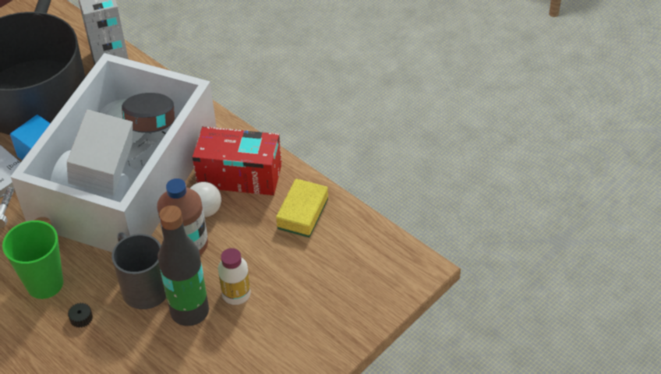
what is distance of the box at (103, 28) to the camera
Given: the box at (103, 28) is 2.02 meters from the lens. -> The depth is 2.02 meters.
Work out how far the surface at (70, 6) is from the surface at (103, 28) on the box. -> Straight line: 0.28 meters.
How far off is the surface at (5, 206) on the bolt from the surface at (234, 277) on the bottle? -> Straight line: 0.43 meters.
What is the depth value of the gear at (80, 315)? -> That's 1.77 meters.
